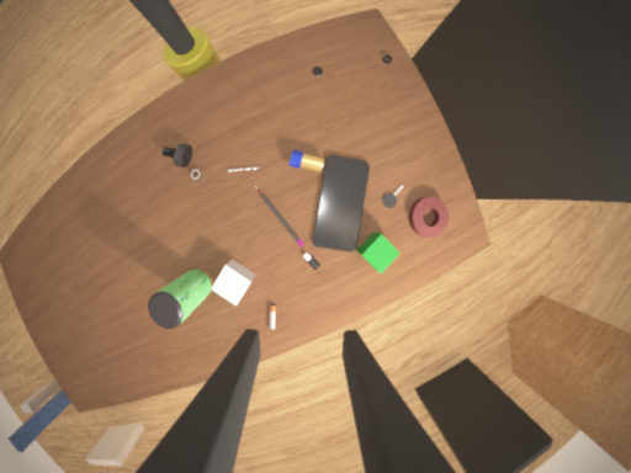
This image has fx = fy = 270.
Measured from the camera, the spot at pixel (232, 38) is 113.4cm away.
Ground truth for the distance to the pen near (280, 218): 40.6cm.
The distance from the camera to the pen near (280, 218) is 40.6cm.
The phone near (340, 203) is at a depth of 40.8cm.
